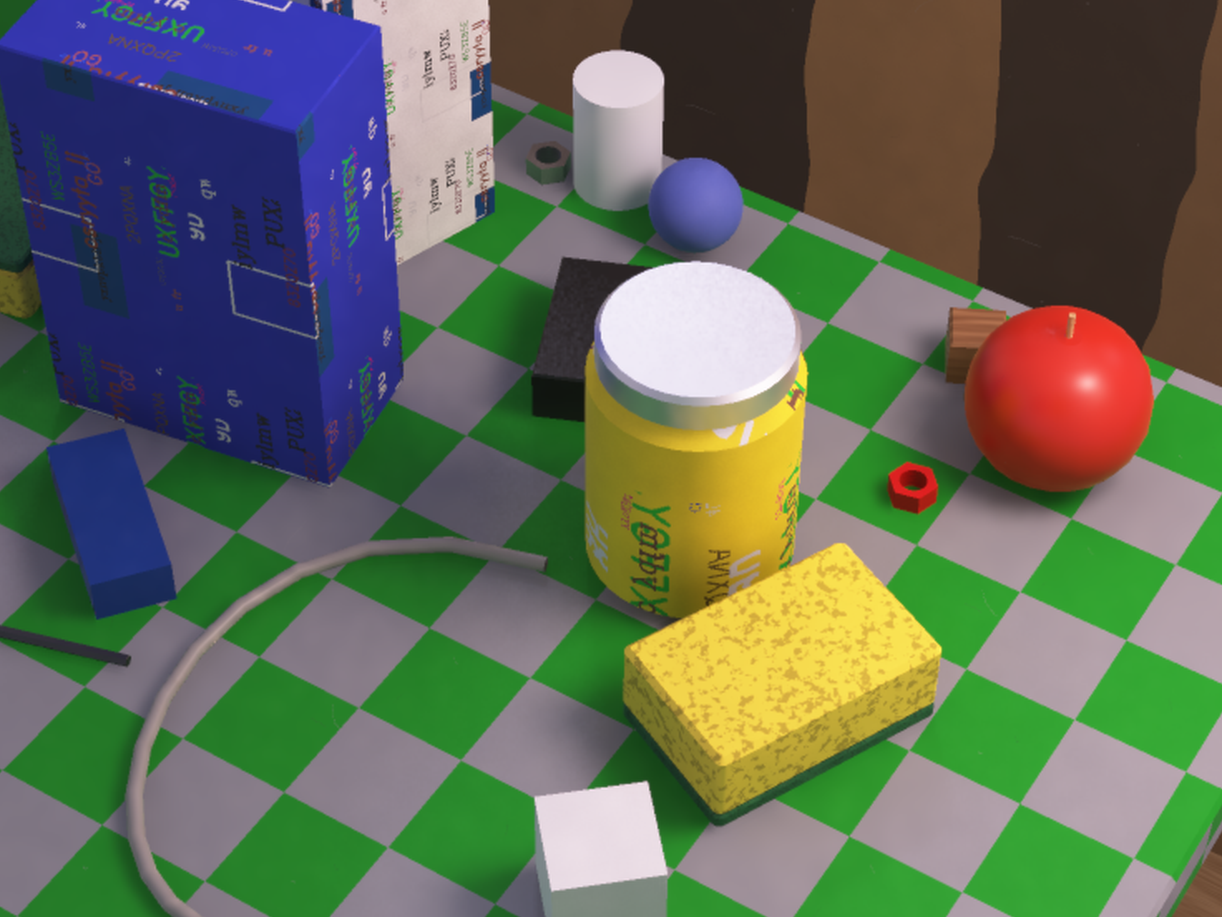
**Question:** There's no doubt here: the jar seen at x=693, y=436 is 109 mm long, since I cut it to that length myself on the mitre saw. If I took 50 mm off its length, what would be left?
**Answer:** 59 mm

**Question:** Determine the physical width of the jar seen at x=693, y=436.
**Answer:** 65 mm

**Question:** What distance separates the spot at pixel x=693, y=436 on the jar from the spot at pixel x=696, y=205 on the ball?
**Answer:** 175 mm

